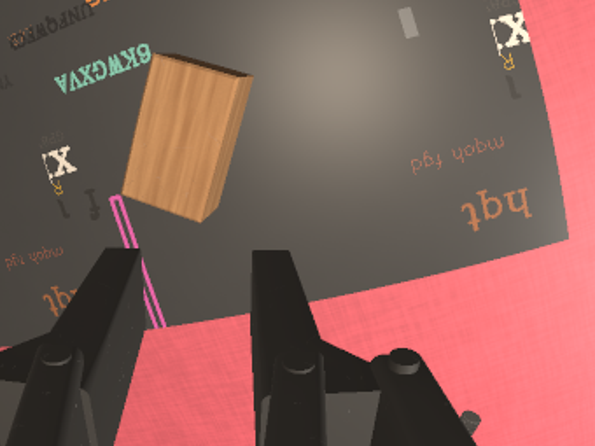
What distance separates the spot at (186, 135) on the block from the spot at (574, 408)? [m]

Approx. 0.222 metres

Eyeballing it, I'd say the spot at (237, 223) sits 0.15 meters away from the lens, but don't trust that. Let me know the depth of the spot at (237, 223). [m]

Approx. 0.237 metres

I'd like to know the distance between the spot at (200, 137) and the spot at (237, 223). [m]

Approx. 0.049 metres

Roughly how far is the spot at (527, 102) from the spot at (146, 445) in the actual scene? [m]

Approx. 0.256 metres

